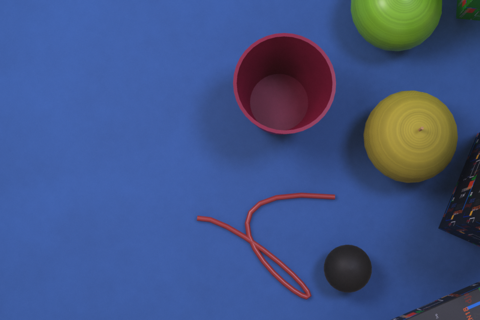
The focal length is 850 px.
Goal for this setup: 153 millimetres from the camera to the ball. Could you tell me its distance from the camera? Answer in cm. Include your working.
True size: about 4.2 cm
Endpoints: (323, 268), (371, 268)
Size in pixels = 371 - 323 = 48 px
Distance from the camera = focal length * true size / size in pixels = 850 * 4.2 / 48 = 74.4 cm
